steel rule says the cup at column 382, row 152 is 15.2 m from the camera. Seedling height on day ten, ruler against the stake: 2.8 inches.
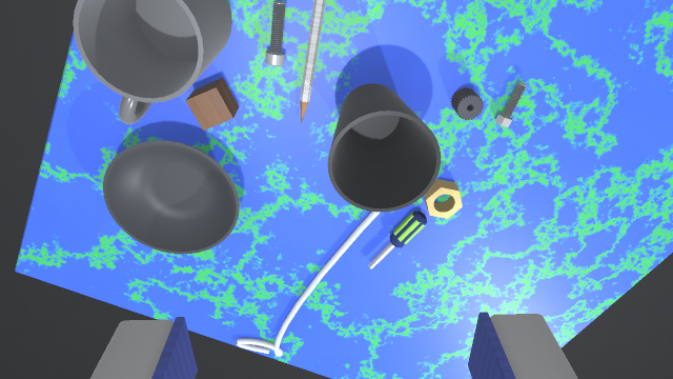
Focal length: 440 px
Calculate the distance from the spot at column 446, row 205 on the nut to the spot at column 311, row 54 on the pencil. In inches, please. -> 7.7 inches
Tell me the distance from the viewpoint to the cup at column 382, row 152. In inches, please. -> I think there's been a mix-up: it looks like 15.2 inches, not 15.2 m.
